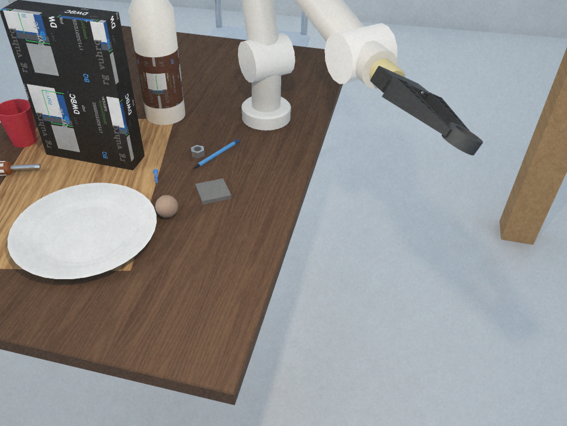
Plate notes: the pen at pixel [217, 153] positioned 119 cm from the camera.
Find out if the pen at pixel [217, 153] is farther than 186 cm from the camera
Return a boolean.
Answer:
False
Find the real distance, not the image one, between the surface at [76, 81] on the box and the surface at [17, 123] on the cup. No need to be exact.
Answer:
I get 22 cm.
